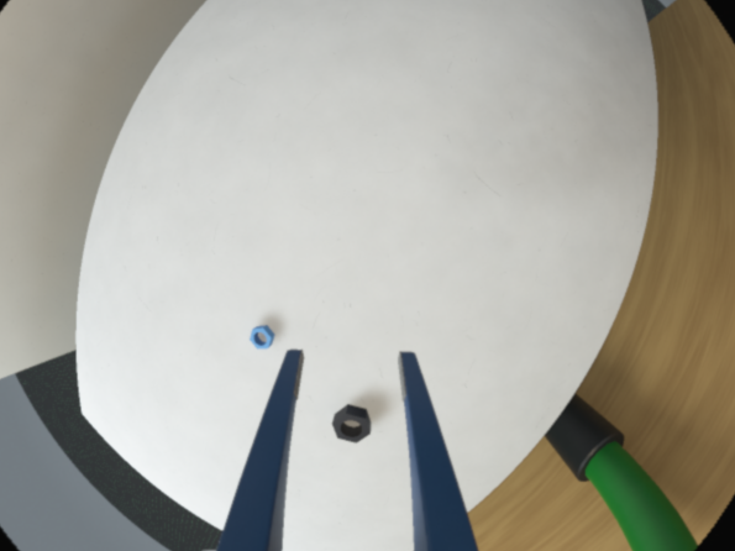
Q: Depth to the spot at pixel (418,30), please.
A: It's about 19 cm away.
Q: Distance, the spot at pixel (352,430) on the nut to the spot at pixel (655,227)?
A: Around 62 cm.
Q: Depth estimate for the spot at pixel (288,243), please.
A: Maybe 22 cm.
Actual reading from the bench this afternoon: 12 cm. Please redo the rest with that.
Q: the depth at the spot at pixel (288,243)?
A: 12 cm from the camera.
